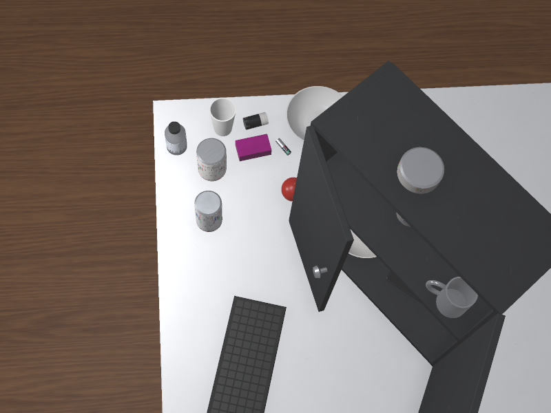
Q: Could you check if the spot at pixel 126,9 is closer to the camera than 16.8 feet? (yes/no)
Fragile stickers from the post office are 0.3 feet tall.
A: yes
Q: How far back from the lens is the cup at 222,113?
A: 7.2 feet
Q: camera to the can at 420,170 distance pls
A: 5.2 feet
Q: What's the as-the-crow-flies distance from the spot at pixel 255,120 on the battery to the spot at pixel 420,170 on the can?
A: 2.4 feet
